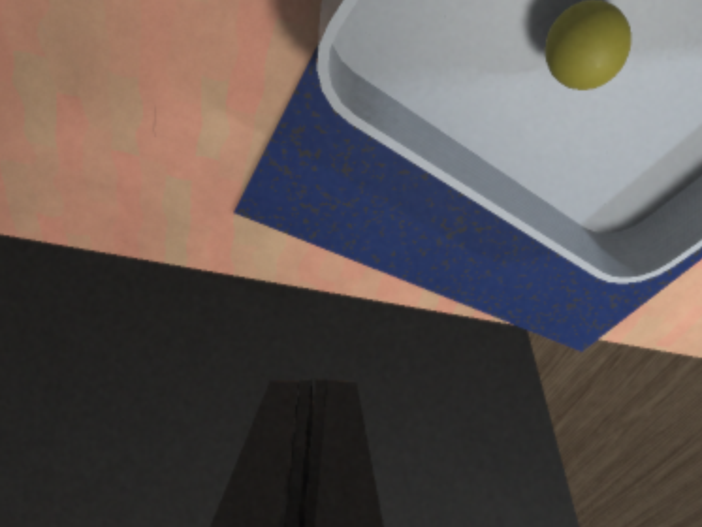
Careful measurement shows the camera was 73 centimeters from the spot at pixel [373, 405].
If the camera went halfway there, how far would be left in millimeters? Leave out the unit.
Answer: 365
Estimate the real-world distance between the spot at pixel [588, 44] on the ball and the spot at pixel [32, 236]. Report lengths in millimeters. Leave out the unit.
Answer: 355
